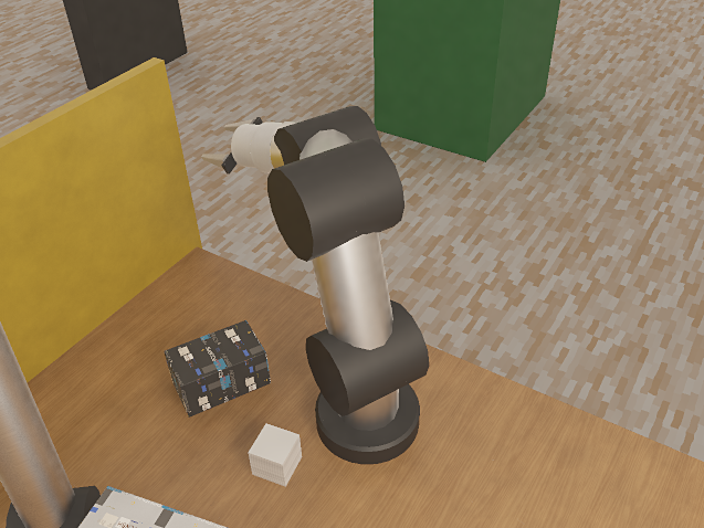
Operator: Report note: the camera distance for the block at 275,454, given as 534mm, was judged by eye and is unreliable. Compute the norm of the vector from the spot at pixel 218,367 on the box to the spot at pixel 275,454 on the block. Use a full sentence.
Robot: The vector from the spot at pixel 218,367 on the box to the spot at pixel 275,454 on the block has a length of 152mm.
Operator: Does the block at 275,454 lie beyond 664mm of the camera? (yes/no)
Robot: Yes.
